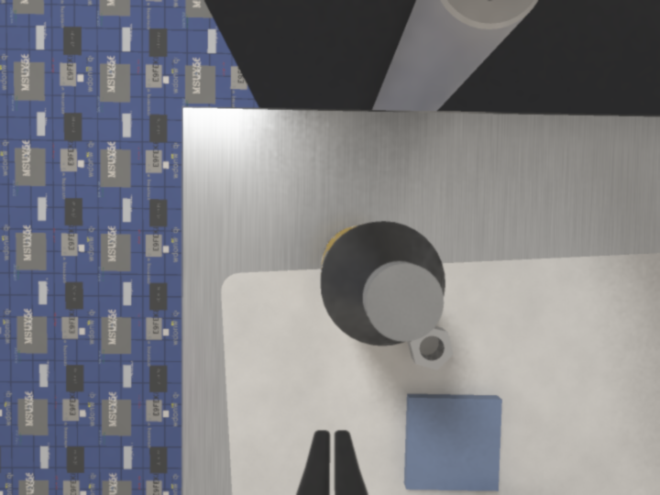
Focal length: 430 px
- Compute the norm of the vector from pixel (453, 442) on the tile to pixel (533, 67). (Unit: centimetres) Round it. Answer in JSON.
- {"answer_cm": 53}
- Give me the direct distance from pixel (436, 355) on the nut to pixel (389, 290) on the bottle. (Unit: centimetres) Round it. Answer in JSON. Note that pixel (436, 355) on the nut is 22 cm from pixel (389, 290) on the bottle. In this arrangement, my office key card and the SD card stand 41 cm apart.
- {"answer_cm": 22}
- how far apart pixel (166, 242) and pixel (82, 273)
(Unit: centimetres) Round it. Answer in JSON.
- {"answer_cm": 22}
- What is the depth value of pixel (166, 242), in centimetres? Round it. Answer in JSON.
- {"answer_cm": 106}
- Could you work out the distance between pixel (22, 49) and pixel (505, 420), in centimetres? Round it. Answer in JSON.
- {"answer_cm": 129}
